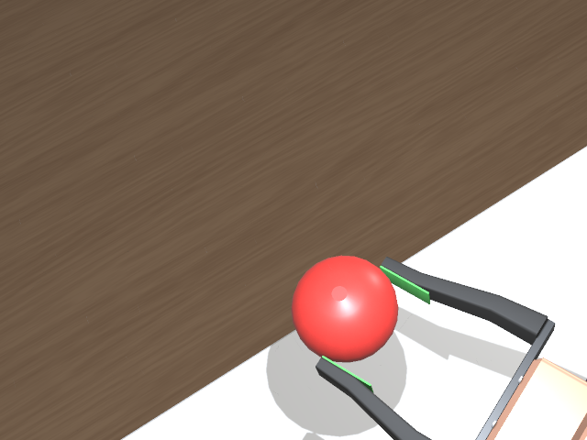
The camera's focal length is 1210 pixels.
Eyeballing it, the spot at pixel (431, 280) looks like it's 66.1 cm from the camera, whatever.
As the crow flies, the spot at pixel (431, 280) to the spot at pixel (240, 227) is 128.9 cm.
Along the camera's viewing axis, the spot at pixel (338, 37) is 231.1 cm out.
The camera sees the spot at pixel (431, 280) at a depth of 81 cm.
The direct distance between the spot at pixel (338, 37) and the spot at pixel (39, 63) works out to 56.9 cm.
